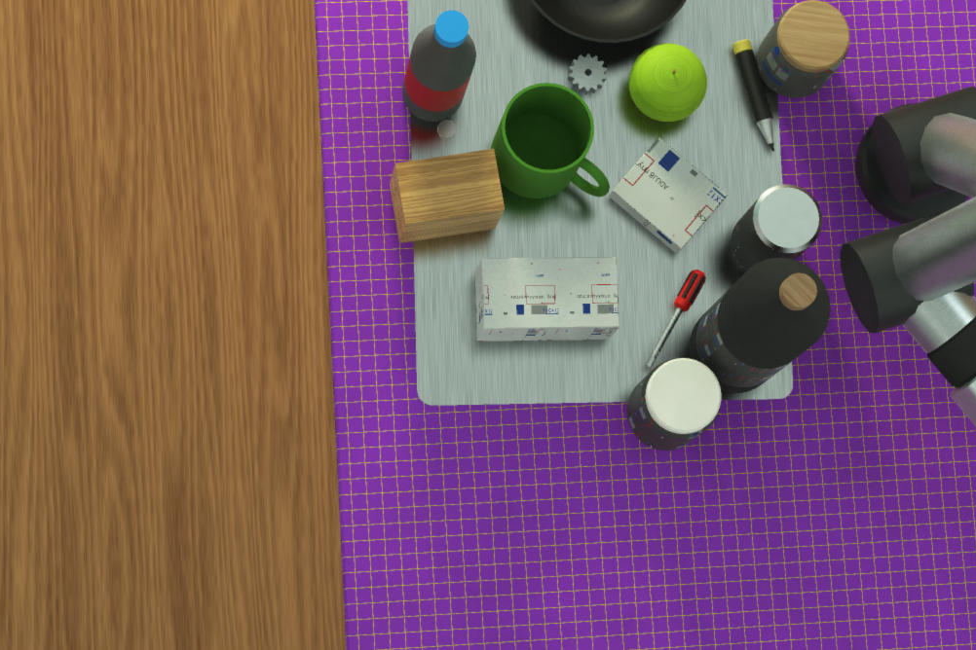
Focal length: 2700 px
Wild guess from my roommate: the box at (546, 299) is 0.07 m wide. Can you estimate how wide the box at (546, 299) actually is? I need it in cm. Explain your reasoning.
Depth ≈ 254.5 cm
Endpoints: (546, 258), (547, 340)
Apparent size = √((547 - 546)² + (340 - 258)²) = 82 px
Actual size = depth · apparent size / focal length = 254.5 · 82 / 2700 = 7.7 cm
